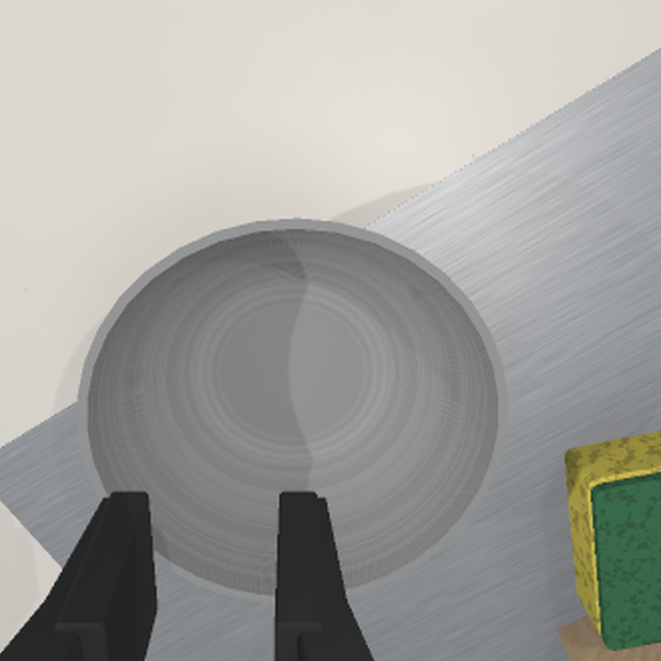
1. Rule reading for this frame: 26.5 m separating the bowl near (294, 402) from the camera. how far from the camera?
I think there's been a mix-up: it looks like 26.5 cm, not 26.5 m.
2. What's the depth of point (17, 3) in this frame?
21.5 cm.
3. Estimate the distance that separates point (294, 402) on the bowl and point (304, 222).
8.8 cm.
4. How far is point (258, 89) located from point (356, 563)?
16.5 cm.
